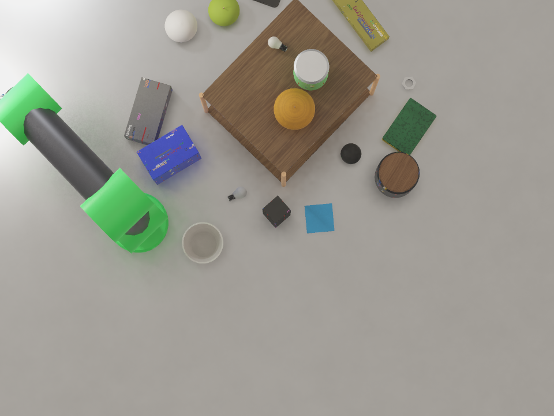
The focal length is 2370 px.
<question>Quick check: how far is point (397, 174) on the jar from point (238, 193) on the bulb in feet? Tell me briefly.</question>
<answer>That's roughly 1.1 ft.</answer>
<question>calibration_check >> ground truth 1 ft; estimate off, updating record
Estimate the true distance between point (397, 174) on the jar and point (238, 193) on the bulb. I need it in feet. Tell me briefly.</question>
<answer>It comes to 1 ft.</answer>
